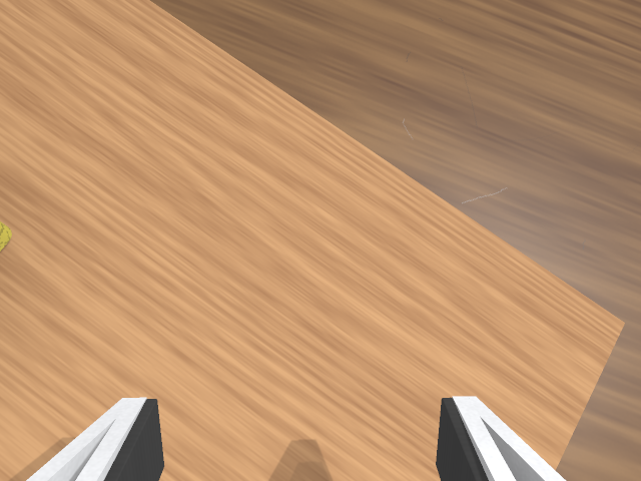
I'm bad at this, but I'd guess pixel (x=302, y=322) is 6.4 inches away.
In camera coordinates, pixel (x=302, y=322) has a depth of 6.6 inches.
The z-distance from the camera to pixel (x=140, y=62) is 7.5 inches.
